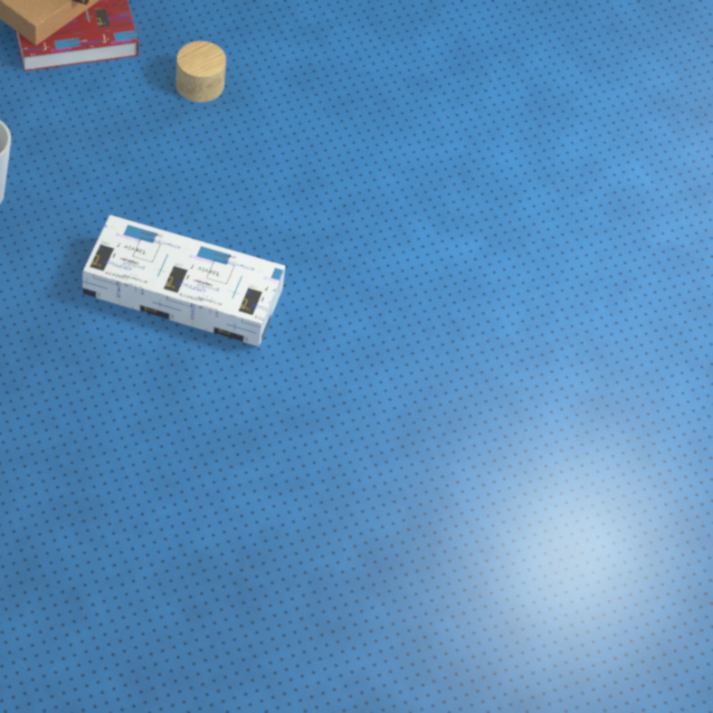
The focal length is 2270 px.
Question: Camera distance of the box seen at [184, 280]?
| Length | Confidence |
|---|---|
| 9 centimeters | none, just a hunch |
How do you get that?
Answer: True size ≈ 21.0 cm
Endpoints: (92, 252), (274, 307)
Apparent size = √((274 - 92)² + (307 - 252)²) = 190 px
Depth = focal length · true size / apparent size = 2270 · 21.0 / 190 = 250.9 cm
